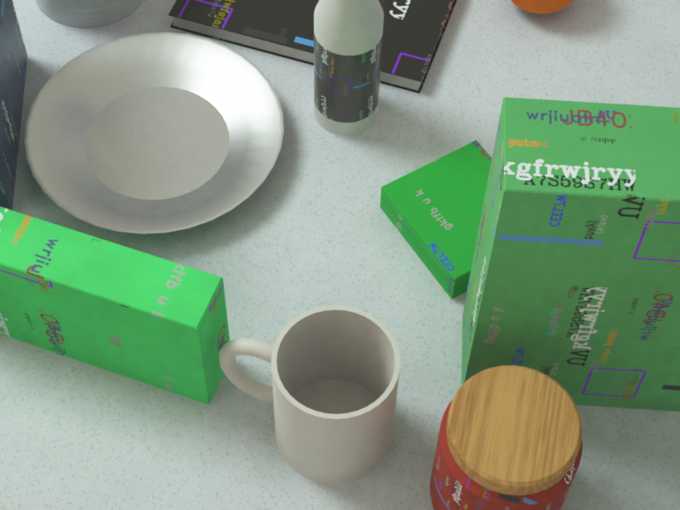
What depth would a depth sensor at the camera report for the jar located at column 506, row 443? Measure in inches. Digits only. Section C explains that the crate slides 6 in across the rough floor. 27.1
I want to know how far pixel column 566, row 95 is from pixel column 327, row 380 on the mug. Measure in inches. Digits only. 11.8
